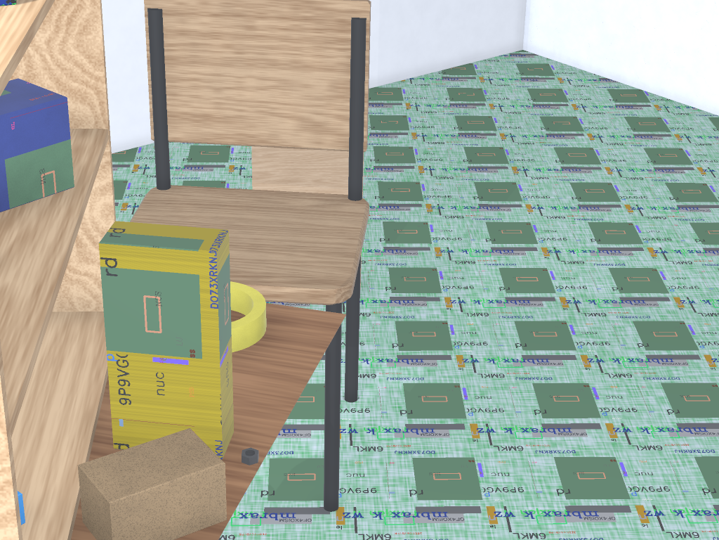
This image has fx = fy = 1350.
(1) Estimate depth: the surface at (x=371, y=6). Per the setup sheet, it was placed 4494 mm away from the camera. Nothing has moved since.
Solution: 4494 mm
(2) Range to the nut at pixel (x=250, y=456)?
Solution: 1038 mm
